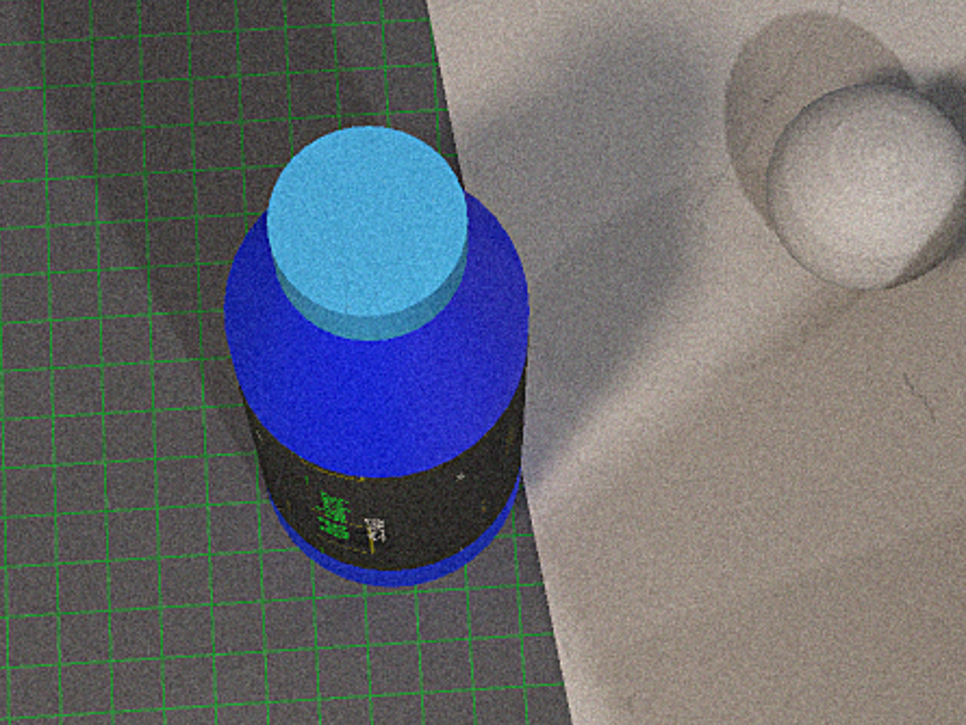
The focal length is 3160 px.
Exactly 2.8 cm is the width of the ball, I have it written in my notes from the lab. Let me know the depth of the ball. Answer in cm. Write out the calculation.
Physical size: about 2.8 cm (given)
Edges: (777, 233), (961, 141)
Size in the image = sqrt((961 - 777)^2 + (233 - 141)^2) = 206 px
Depth = focal length * physical size / size in the image = 3160 * 2.8 / 206 = 43.0 cm
